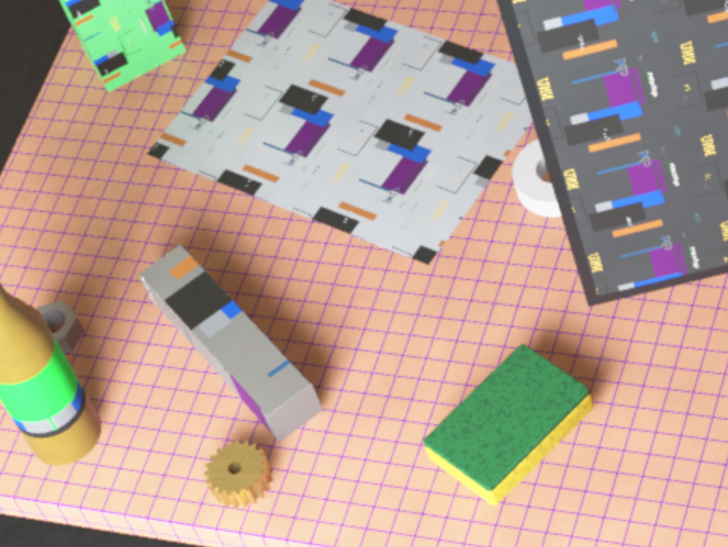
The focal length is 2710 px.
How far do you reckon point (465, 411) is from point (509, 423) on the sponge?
roughly 0.04 metres

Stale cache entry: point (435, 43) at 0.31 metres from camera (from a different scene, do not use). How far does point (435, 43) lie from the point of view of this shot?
2.33 metres from the camera.

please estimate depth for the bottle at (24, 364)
Depth: 2.05 metres.

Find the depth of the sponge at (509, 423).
Roughly 2.04 metres from the viewpoint.

